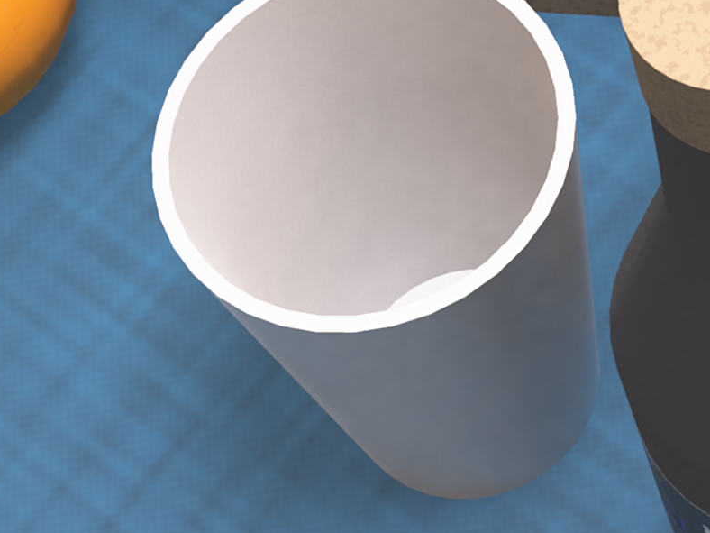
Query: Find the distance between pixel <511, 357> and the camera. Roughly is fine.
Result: Looks like 52cm.
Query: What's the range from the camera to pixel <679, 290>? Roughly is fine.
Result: The camera is 40cm from pixel <679, 290>.
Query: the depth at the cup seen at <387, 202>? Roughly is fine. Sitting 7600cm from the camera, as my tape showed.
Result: Roughly 58cm. The 7600cm figure must have the wrong number or unit.
